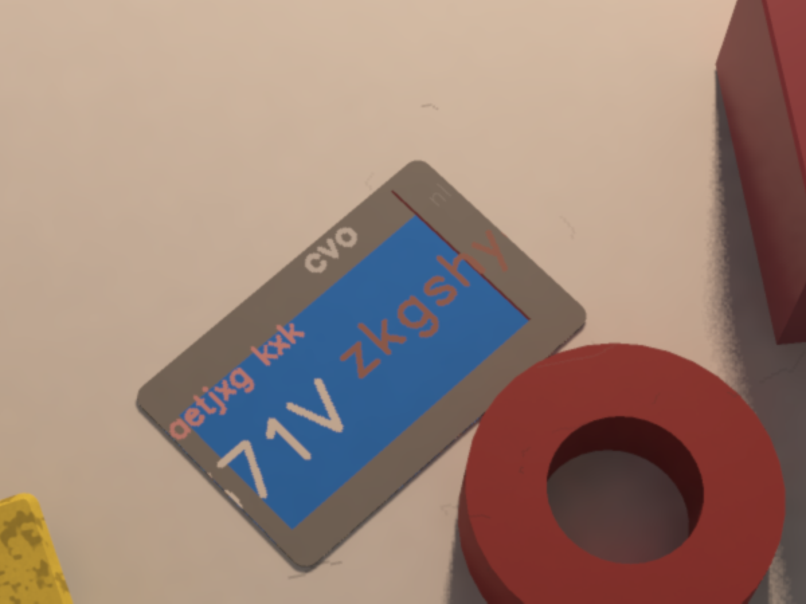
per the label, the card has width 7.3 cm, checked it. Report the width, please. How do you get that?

Real span = 7.3 cm, as given
Answer: 7.3 cm
